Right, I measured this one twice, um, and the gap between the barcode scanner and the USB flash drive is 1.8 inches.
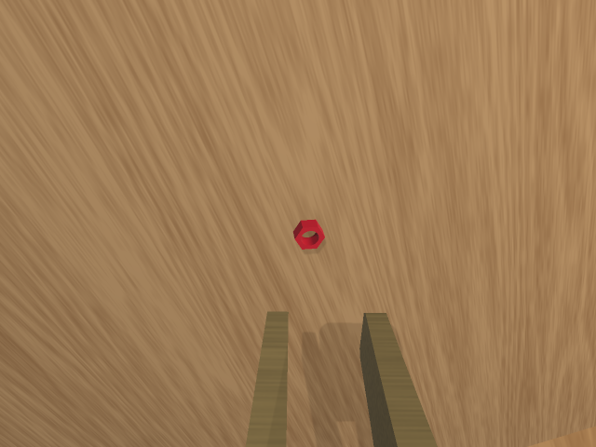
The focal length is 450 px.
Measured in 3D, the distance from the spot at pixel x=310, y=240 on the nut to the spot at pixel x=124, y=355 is 3.7 inches.
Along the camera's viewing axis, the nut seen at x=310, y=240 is 6.6 inches out.
